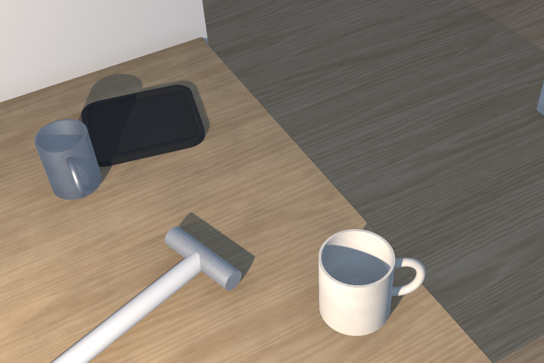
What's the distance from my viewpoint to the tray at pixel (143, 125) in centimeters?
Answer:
~106.2 cm
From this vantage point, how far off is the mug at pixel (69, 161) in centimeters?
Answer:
~89.8 cm
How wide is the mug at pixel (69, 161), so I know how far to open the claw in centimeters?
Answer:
~6.8 cm
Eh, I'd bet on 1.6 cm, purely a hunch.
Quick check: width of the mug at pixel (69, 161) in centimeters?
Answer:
~6.8 cm
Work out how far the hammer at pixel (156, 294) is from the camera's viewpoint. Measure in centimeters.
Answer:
~79.9 cm
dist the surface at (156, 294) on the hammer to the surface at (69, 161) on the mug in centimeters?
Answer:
~22.5 cm
